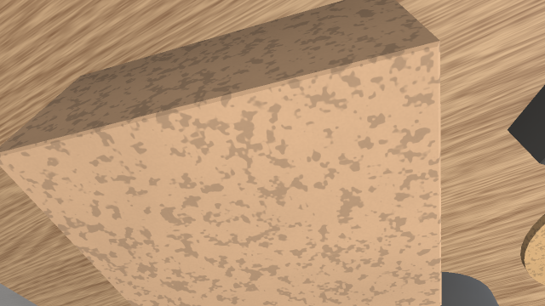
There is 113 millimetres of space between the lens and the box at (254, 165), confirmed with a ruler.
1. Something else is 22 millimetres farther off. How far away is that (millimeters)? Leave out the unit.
135
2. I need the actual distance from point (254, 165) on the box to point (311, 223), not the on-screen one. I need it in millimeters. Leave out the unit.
34
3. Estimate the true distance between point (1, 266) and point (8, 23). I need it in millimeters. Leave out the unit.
197
